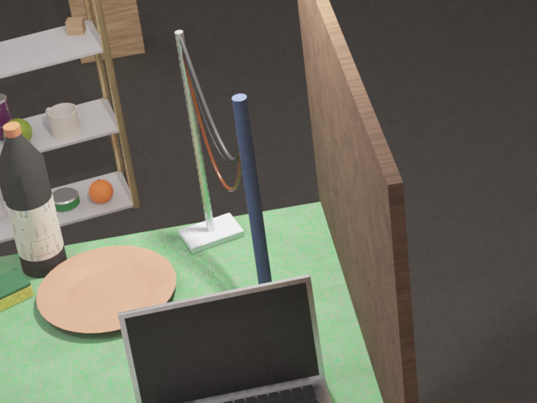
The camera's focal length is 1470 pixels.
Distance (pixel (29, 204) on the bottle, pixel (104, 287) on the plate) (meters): 0.21
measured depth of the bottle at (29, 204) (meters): 2.69
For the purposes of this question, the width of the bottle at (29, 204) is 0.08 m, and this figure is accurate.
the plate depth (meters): 2.56
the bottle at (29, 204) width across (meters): 0.08
